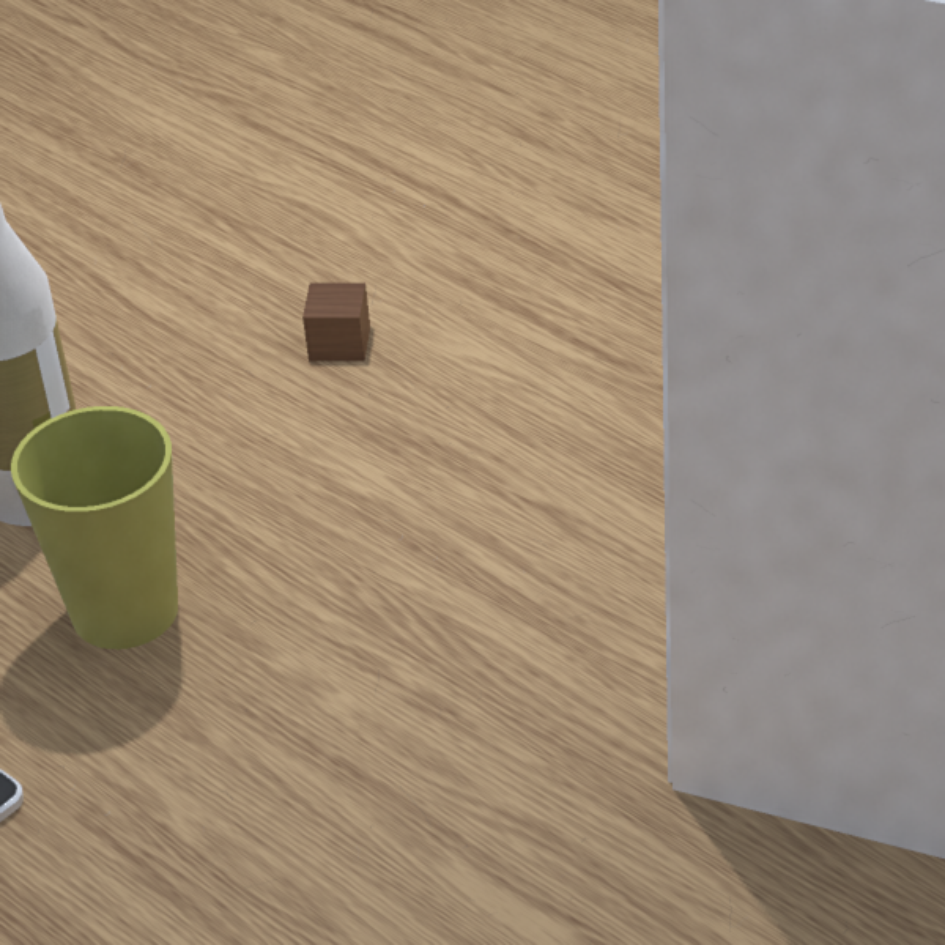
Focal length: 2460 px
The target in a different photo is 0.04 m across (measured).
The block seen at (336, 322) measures 0.04 m across.
